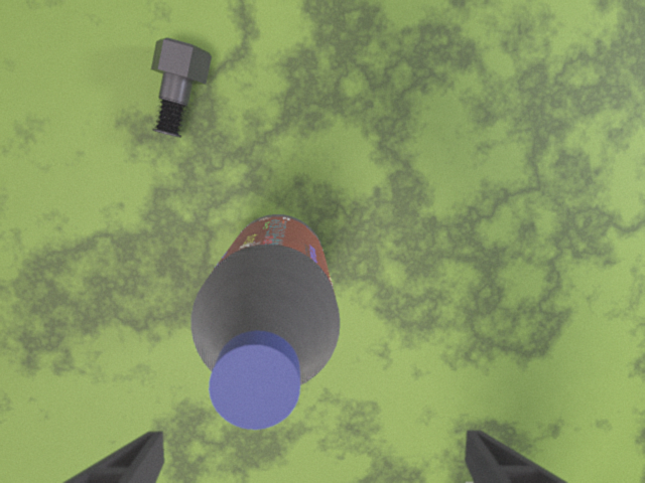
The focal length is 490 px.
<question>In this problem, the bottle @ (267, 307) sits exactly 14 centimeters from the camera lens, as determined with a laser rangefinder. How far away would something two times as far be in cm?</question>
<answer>Going by the figure you gave, it's 28 centimeters.</answer>
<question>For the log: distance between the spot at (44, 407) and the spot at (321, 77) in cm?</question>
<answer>It comes to 23.7 centimeters.</answer>
